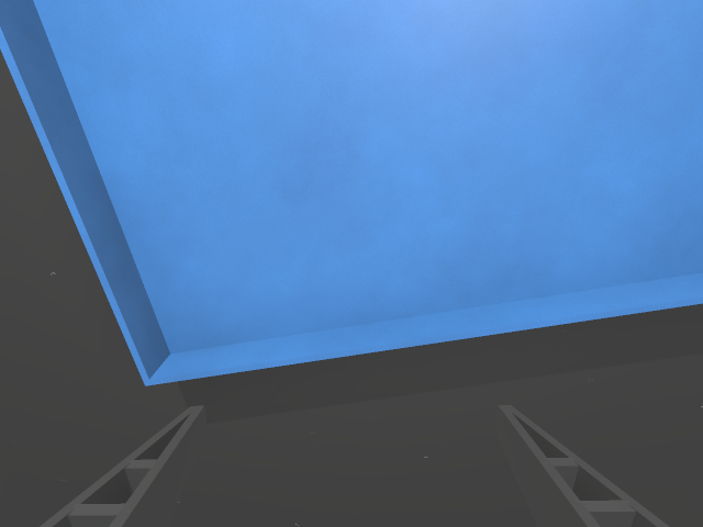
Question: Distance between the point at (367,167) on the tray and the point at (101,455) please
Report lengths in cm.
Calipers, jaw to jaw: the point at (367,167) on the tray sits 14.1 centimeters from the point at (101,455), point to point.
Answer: 14.1 centimeters

